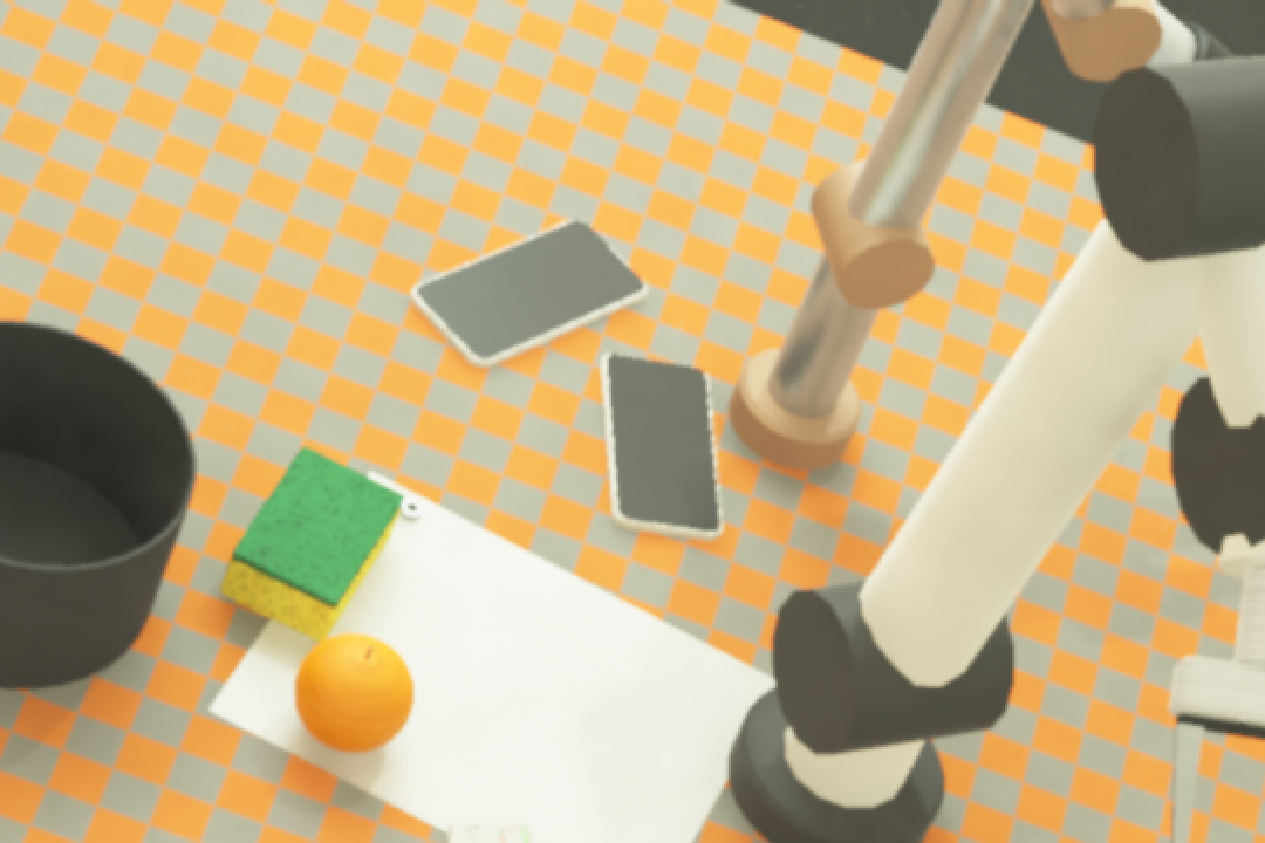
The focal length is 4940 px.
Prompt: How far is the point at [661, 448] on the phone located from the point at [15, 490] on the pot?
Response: 0.44 m

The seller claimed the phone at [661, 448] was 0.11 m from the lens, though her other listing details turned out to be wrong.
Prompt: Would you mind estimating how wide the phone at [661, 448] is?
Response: 0.07 m

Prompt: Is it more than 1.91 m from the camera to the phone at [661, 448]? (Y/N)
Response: Y

